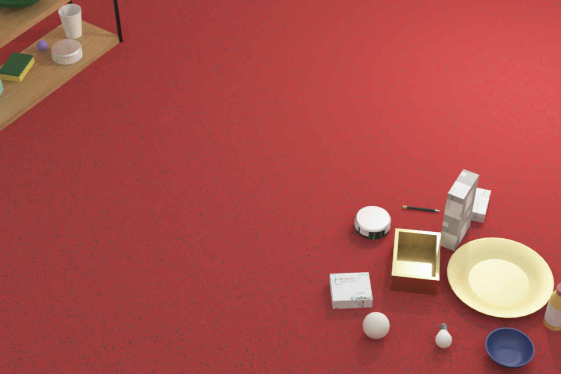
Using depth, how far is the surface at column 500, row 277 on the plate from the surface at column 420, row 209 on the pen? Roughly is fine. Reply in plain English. In the real scene, the surface at column 500, row 277 on the plate and the surface at column 420, row 209 on the pen are separated by 0.3 m, point to point.
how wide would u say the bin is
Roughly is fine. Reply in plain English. The width of the bin is 0.1 m.
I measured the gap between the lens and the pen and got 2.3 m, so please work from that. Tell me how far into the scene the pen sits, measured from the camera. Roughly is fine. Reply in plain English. The depth of the pen is 2.3 m.
